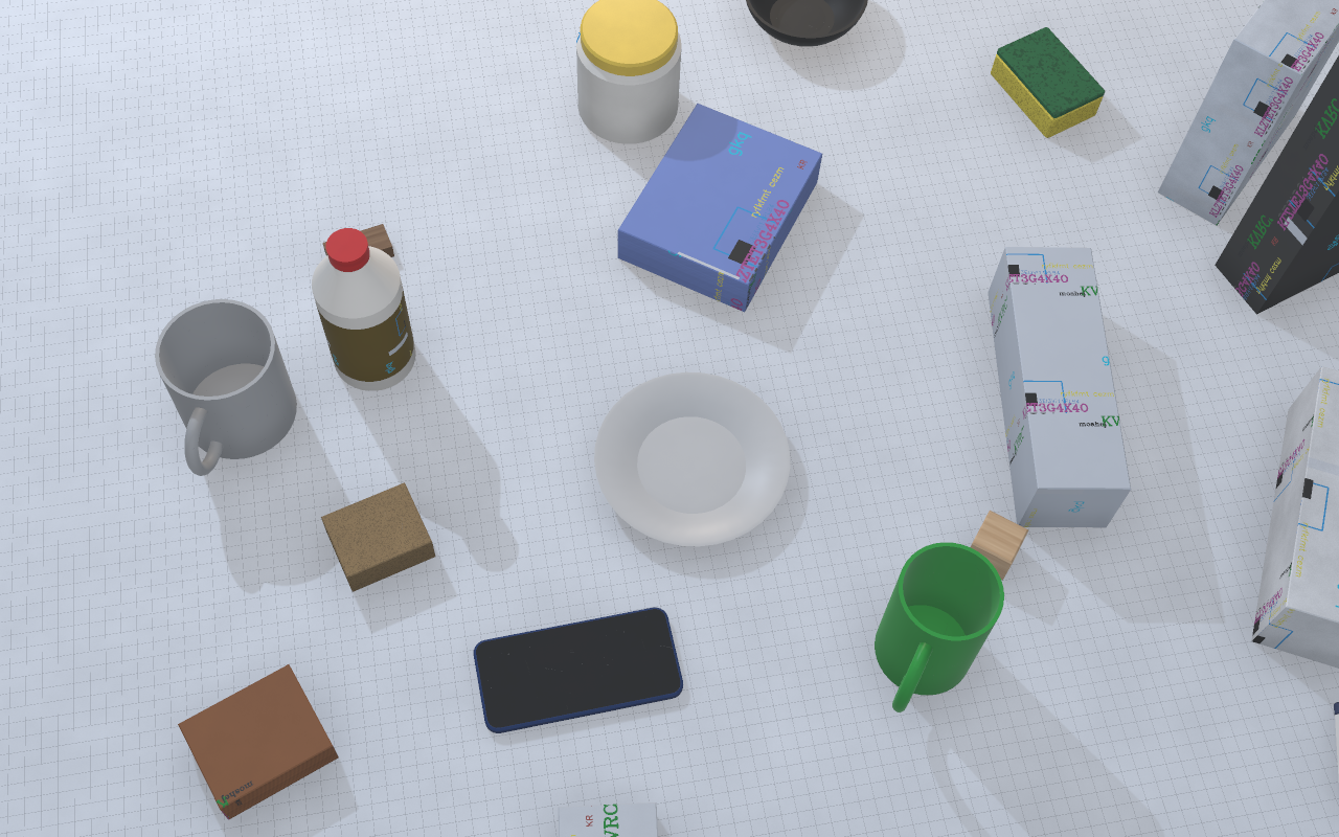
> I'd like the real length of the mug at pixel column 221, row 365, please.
12.3 centimeters
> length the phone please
14.5 centimeters
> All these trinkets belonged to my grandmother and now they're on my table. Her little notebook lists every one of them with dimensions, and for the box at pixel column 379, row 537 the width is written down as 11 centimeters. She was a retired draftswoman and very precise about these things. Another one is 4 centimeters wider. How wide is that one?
15 centimeters
